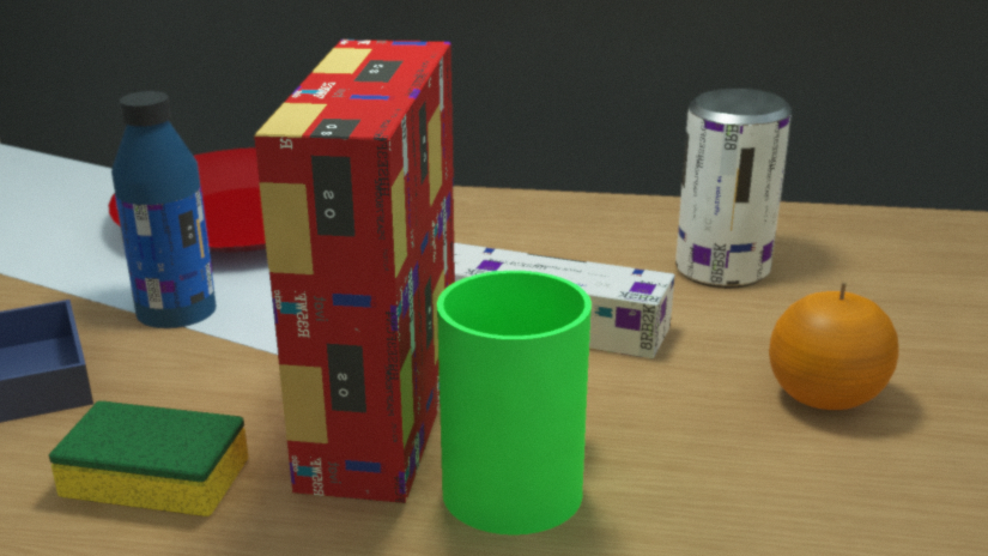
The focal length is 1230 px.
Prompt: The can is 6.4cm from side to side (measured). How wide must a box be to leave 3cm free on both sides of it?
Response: 12.4cm

